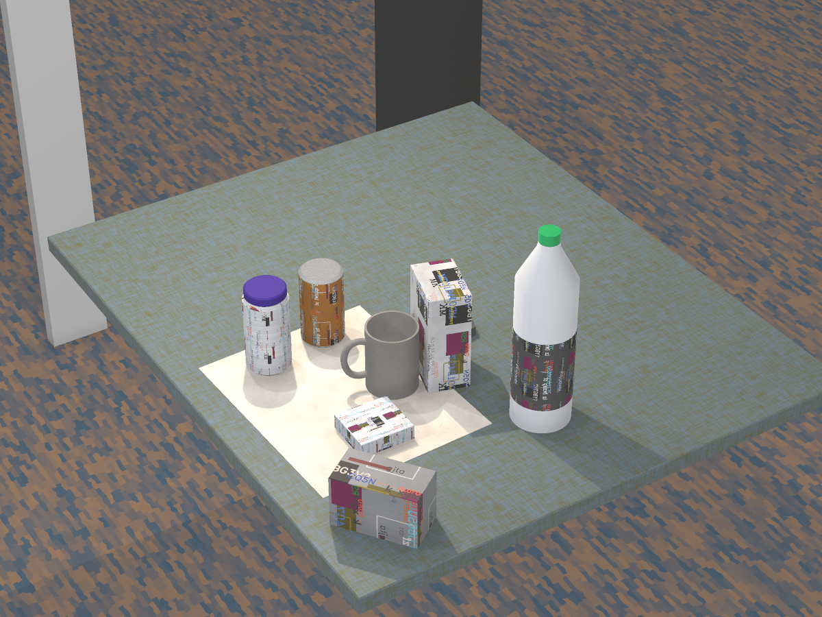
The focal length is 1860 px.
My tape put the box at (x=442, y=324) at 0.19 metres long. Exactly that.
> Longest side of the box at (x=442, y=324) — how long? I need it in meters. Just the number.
0.19
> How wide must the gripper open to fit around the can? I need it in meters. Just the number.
0.07
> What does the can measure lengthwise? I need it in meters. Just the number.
0.14
